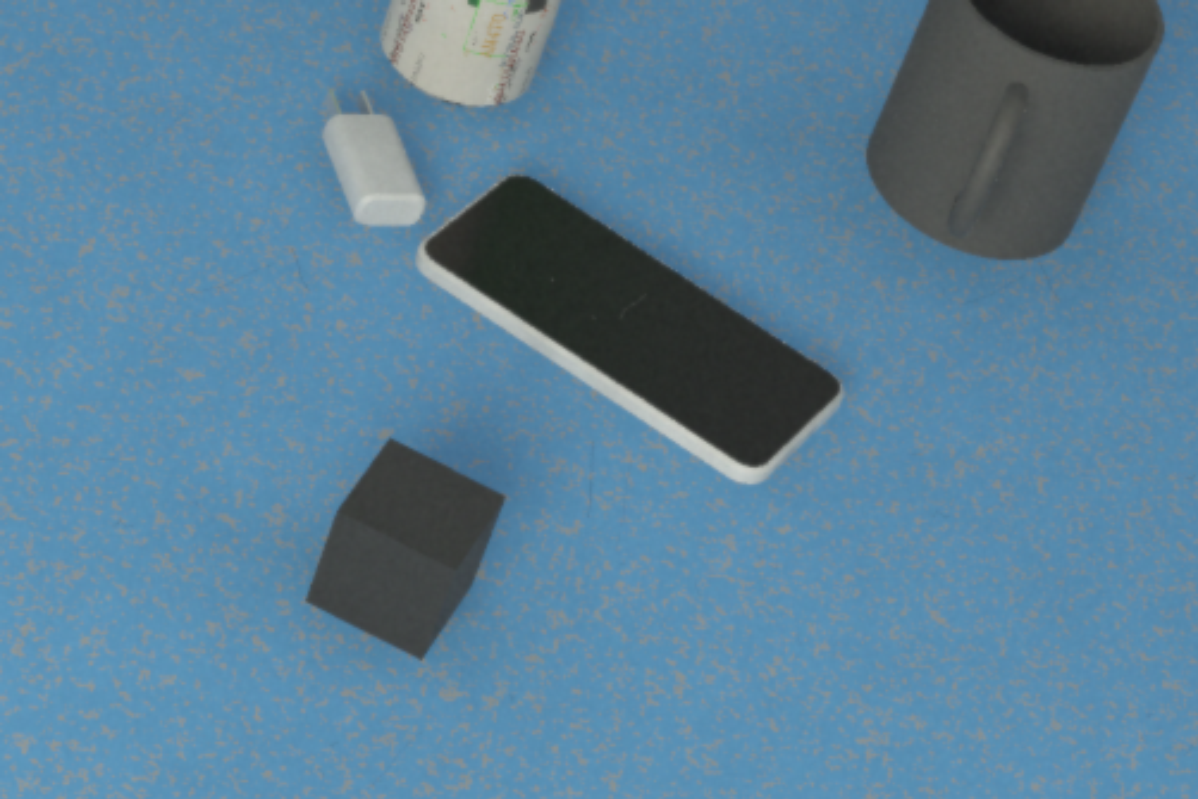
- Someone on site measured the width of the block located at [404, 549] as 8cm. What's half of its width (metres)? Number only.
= 0.04
